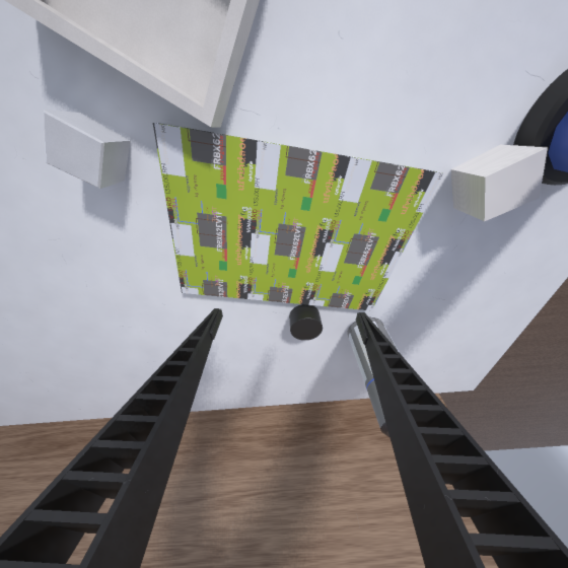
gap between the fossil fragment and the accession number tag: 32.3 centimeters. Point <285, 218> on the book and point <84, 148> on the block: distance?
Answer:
15.6 centimeters.
